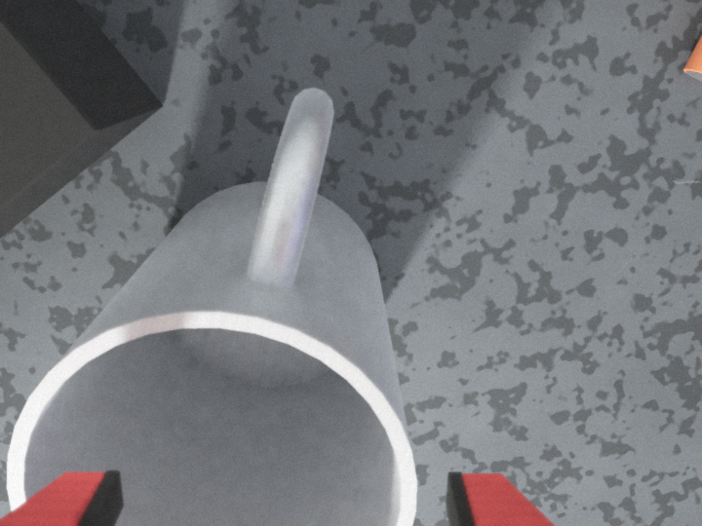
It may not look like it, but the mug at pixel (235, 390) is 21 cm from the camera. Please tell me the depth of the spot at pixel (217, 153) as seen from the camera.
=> About 19.5 cm.
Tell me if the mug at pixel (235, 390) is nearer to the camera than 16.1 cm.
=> No.
